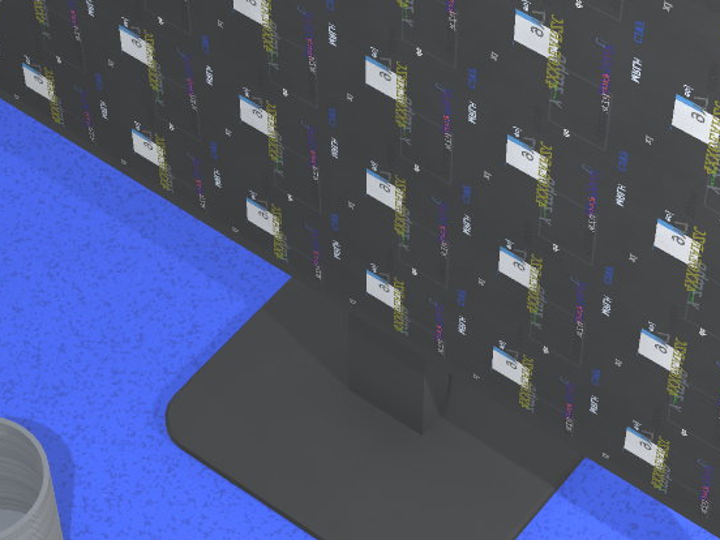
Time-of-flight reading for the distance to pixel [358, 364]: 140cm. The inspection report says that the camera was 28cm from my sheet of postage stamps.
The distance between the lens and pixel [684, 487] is 124cm.
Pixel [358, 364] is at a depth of 140cm.
